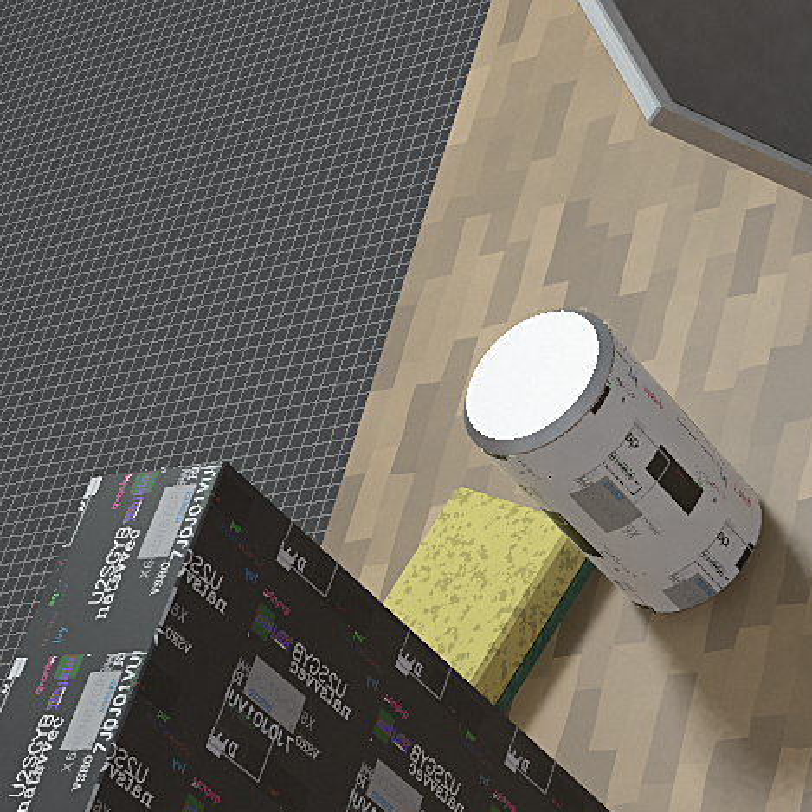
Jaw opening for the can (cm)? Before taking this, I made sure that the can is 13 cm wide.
13 cm
